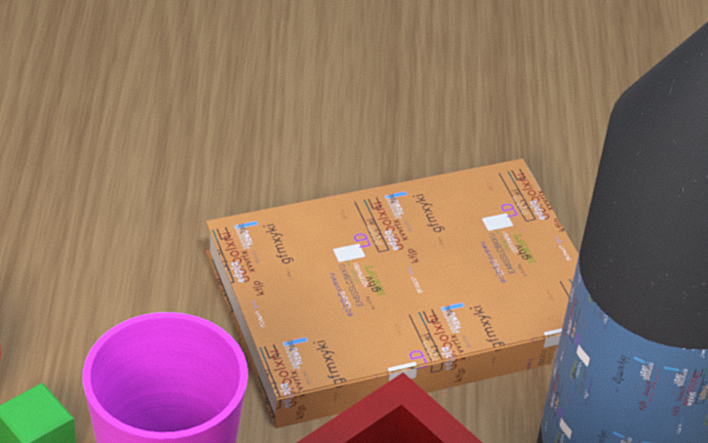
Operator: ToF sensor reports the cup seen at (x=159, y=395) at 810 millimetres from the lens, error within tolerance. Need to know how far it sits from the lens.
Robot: 810 millimetres
